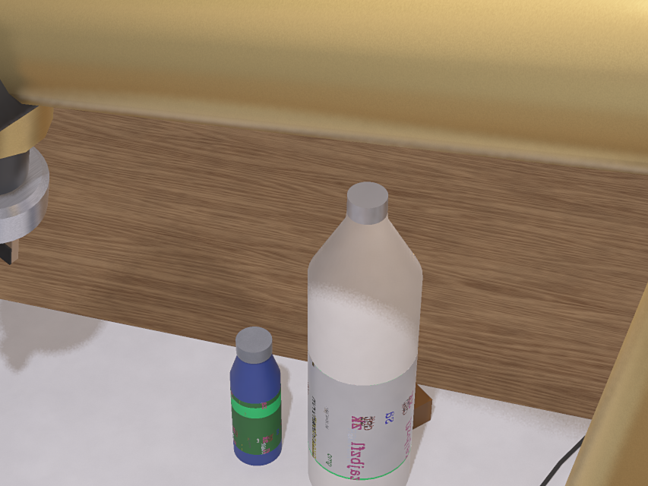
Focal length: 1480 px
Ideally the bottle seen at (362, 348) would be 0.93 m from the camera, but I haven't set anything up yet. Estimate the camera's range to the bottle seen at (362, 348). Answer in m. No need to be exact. 1.12
